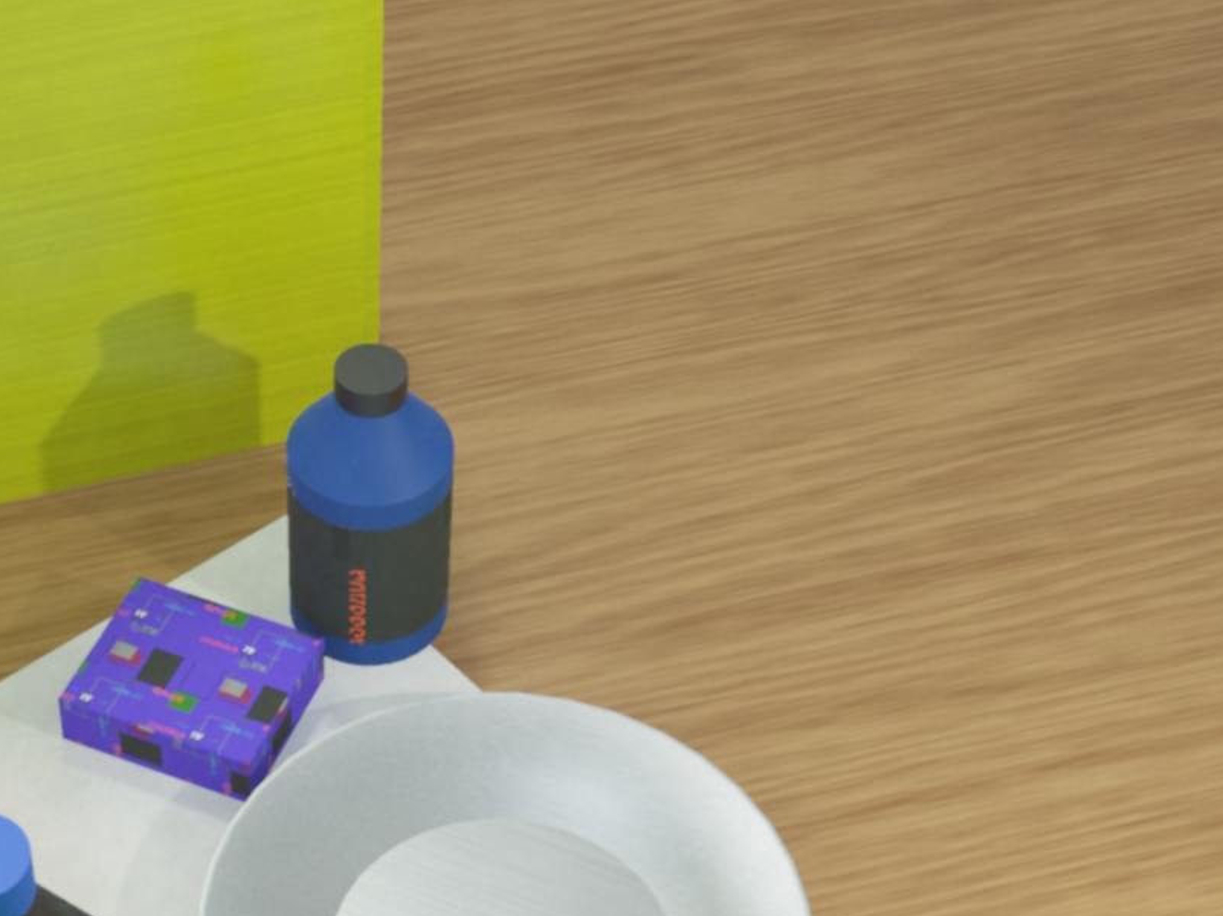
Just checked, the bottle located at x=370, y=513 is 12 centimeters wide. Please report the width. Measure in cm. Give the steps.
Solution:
Real span ≈ 12.0 cm (given)
So the width is 12.0 cm.
